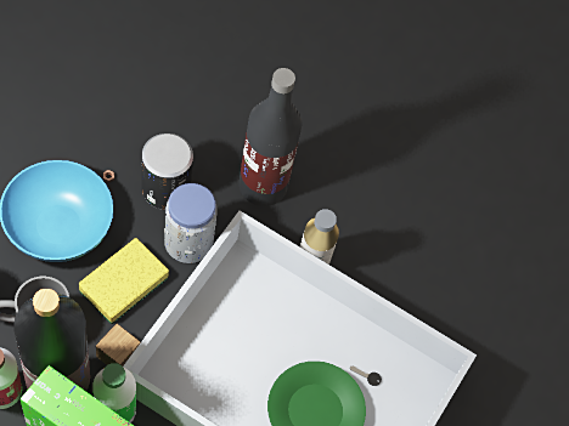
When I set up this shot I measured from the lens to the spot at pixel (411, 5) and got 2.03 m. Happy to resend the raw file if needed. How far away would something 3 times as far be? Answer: 6.09 m
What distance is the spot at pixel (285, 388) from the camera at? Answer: about 1.7 m
